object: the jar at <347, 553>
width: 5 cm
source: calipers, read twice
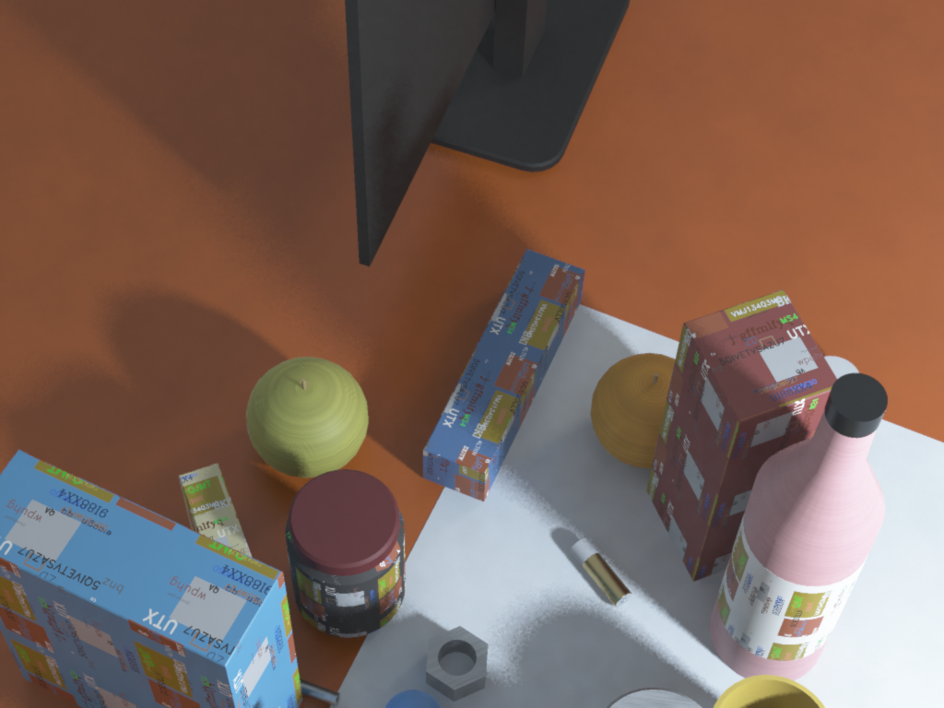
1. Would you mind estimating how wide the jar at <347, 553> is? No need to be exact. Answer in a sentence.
Width-wise, the jar at <347, 553> comes in at 5 cm.
